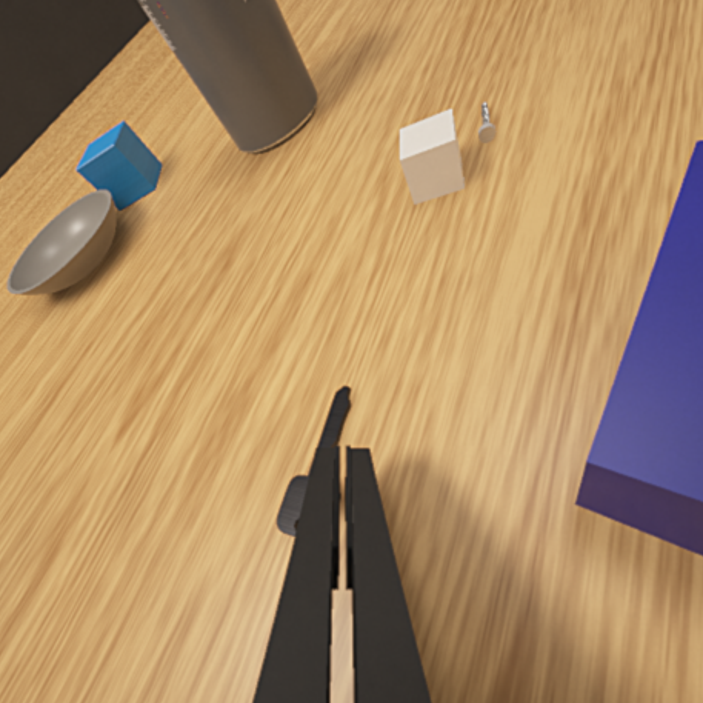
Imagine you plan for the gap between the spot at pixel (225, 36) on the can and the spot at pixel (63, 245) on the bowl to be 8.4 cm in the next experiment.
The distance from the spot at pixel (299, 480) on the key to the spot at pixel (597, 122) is 17.5 cm.
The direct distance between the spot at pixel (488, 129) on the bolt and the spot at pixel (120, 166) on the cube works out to 27.1 cm.
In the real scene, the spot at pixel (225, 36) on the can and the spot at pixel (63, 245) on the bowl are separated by 21.4 cm, point to point.
